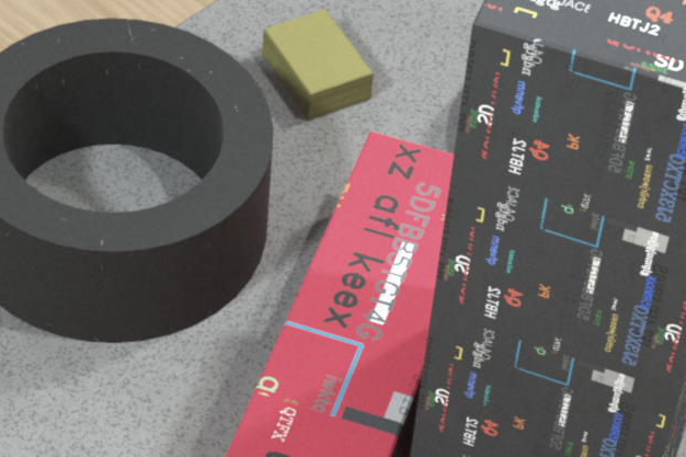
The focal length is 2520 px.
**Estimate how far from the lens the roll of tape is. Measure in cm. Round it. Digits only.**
83

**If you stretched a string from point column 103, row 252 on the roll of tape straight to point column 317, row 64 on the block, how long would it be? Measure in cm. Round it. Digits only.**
15

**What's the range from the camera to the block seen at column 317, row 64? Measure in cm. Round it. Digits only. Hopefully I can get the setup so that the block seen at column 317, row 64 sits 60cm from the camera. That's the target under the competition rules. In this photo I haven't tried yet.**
94

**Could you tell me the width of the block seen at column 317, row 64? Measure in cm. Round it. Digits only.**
3

